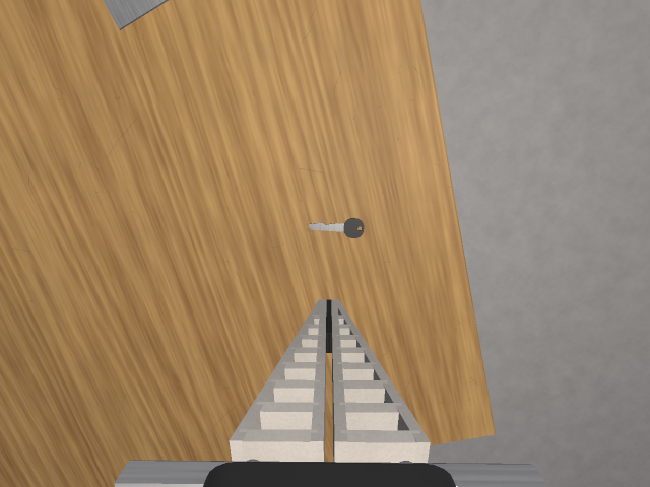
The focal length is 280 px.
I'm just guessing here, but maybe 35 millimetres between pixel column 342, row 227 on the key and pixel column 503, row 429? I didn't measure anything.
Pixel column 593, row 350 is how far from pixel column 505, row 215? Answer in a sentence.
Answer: The vector from pixel column 505, row 215 to pixel column 593, row 350 has a length of 619 millimetres.
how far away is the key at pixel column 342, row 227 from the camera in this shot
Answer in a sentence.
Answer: Relative to the camera, the key at pixel column 342, row 227 sits at a depth of 268 millimetres.
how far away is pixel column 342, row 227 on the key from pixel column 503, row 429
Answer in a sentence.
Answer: Taking depth into account, pixel column 342, row 227 on the key and pixel column 503, row 429 are 1327 millimetres apart.
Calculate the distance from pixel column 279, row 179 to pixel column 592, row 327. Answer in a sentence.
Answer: The straight-line distance between pixel column 279, row 179 and pixel column 592, row 327 is 1302 millimetres.
